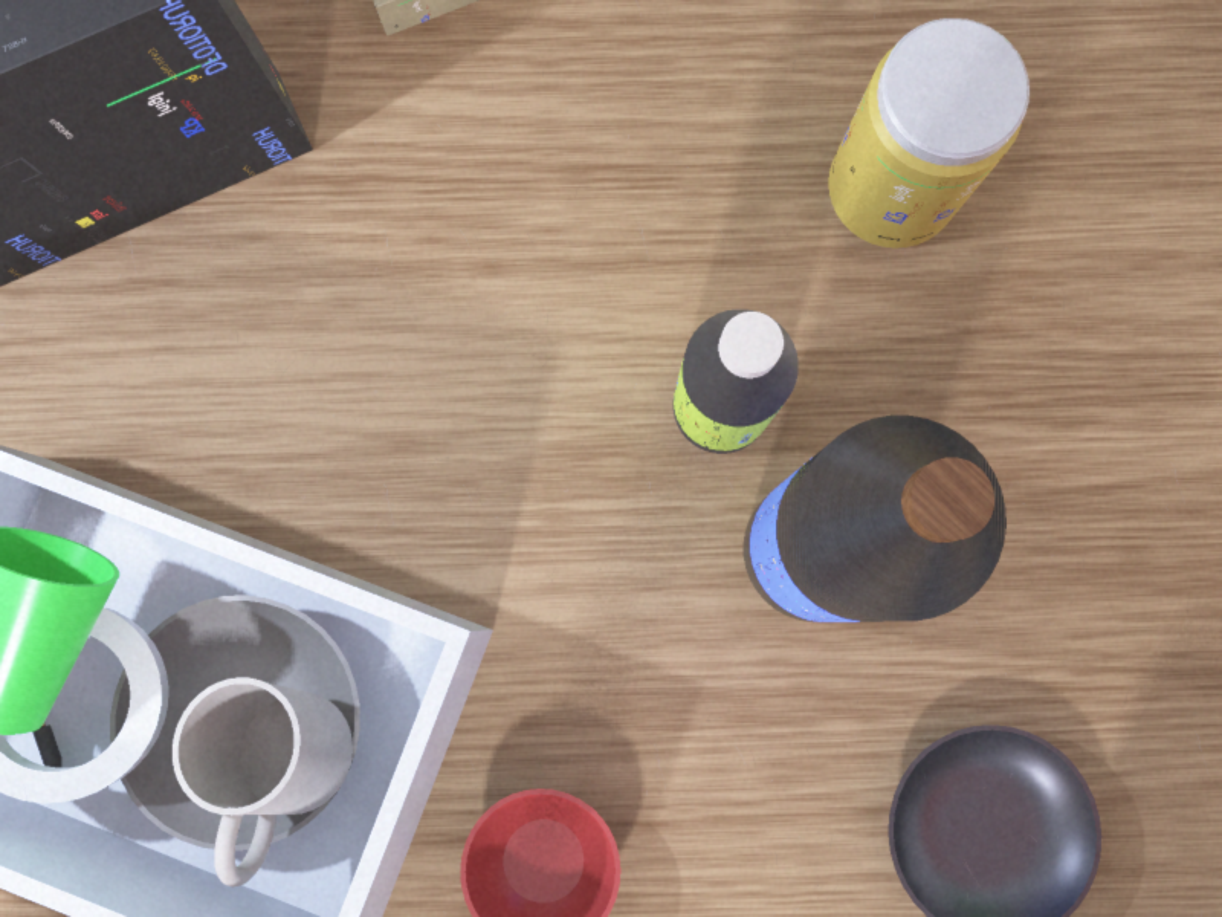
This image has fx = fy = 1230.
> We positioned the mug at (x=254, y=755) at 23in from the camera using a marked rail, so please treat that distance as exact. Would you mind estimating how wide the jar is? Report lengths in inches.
2.6in
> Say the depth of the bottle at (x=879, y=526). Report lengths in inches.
15.8in
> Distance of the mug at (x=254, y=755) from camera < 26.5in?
yes
